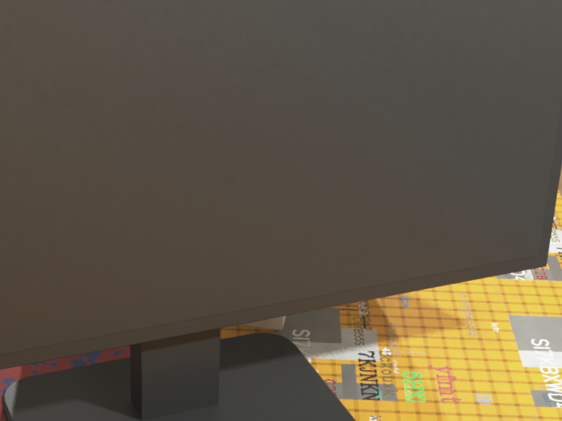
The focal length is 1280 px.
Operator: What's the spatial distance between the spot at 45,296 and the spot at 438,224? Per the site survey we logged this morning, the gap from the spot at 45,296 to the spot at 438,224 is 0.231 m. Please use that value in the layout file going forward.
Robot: 0.231 m
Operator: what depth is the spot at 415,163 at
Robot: 0.716 m
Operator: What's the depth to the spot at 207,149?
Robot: 0.658 m
